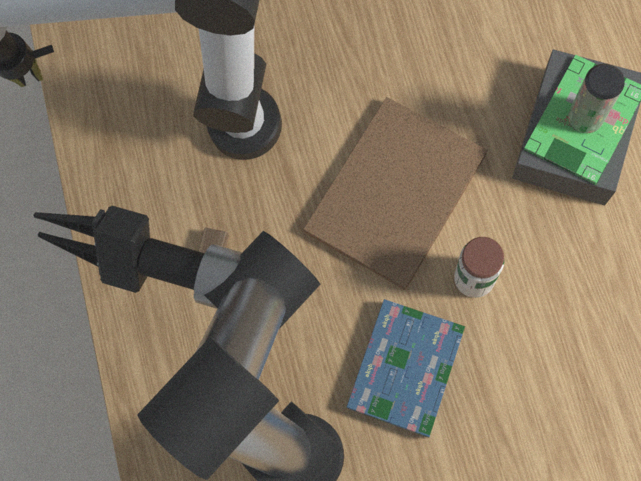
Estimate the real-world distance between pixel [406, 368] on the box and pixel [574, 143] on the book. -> 42.1 cm
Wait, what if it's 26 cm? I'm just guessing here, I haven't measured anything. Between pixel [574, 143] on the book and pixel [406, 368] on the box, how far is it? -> 42.1 cm
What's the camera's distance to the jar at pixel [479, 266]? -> 122.3 cm
